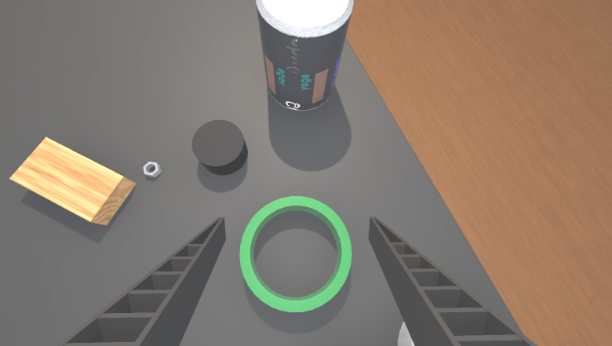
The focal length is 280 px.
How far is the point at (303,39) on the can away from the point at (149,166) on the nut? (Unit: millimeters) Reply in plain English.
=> The segment joining the point at (303,39) on the can and the point at (149,166) on the nut has a length of 187 mm.
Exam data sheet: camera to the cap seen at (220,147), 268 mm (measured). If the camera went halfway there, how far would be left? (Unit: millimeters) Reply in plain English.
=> It works out to 134 mm.
